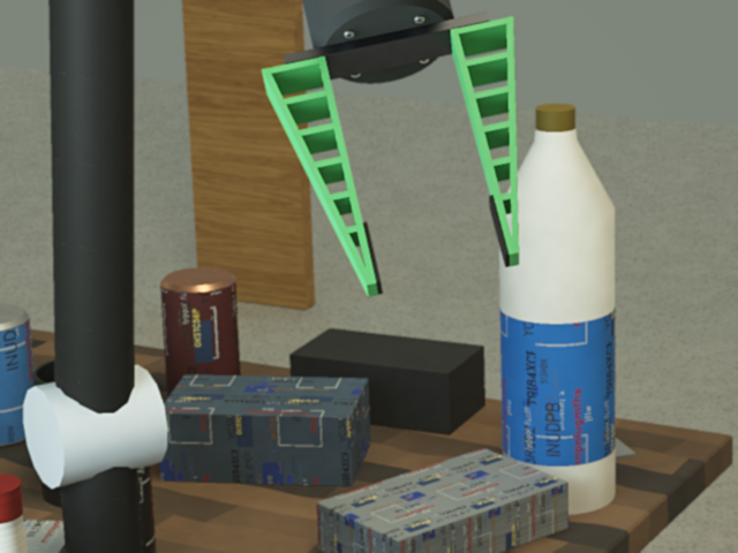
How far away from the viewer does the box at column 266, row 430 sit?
around 68.8 inches

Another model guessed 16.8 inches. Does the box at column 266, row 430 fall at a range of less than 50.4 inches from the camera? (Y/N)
N

